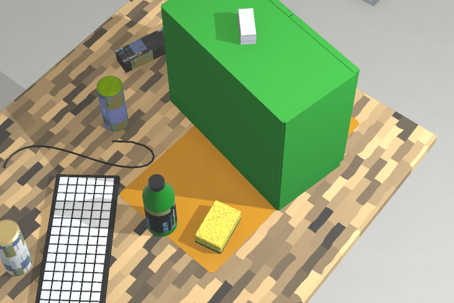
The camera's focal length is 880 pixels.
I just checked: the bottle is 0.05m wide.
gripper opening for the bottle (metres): 0.05
